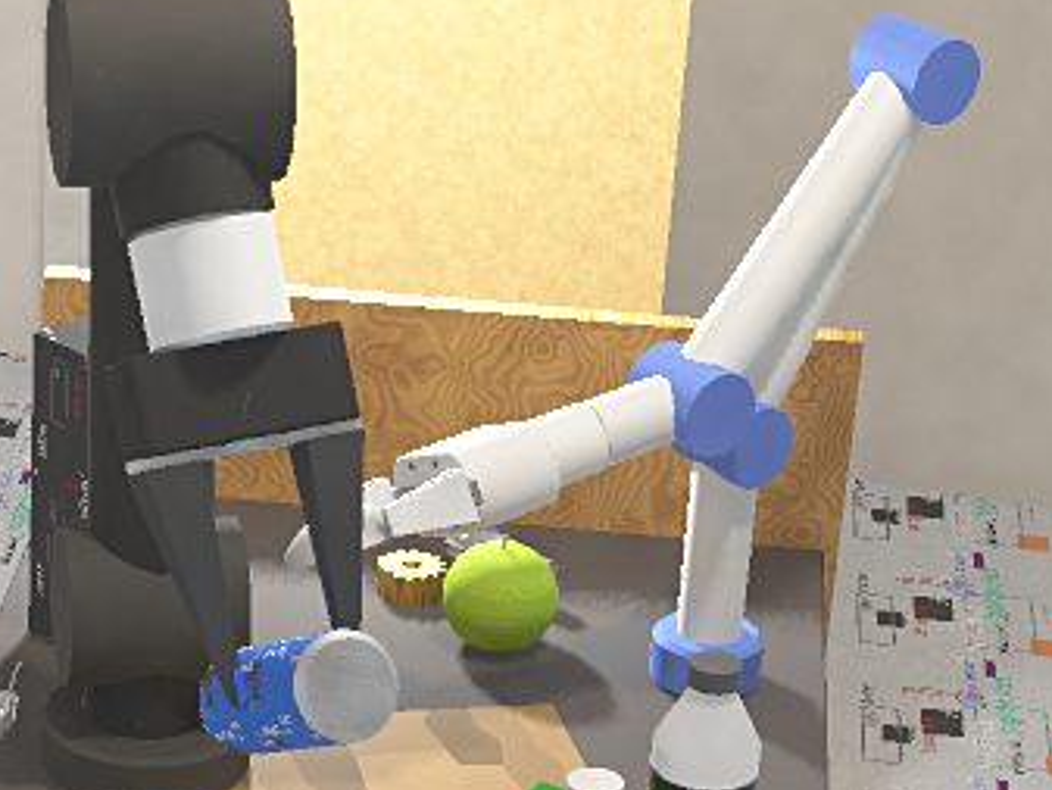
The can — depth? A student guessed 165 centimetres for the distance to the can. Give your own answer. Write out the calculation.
True span ≈ 5.1 cm
Edge pixels: (290, 641), (308, 749)
Span in pixels = √((308 − 290)² + (749 − 641)²) = 109 px
Focal length ≈ 3800 px
Distance = focal length × true span ÷ span in pixels = 3800 × 5.1 ÷ 109 = 177.8 cm
